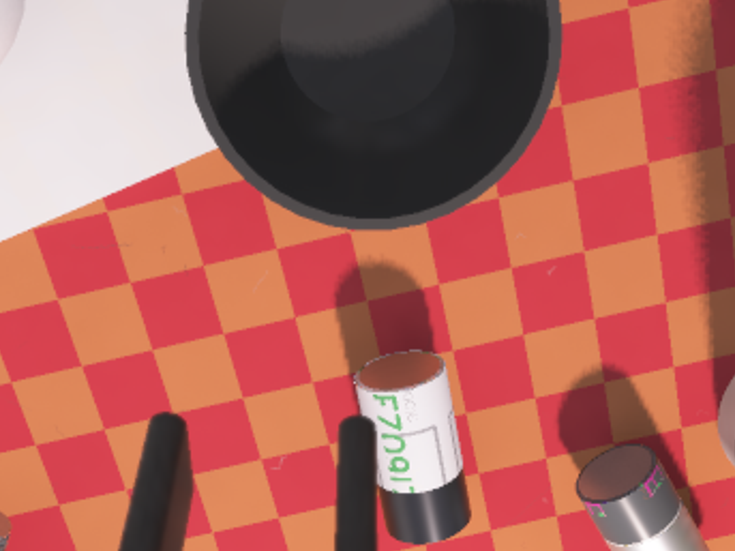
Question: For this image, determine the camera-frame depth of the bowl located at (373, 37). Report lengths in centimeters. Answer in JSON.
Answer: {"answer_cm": 27.2}

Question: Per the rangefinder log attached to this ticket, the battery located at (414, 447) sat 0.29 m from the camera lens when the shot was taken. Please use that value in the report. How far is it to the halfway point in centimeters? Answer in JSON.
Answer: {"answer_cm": 14.5}

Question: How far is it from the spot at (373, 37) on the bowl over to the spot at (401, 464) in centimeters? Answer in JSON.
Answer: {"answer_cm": 11.6}

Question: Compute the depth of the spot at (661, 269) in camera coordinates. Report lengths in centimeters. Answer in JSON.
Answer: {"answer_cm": 30.5}

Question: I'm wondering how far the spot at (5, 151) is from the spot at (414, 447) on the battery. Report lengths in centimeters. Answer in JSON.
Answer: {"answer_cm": 13.6}

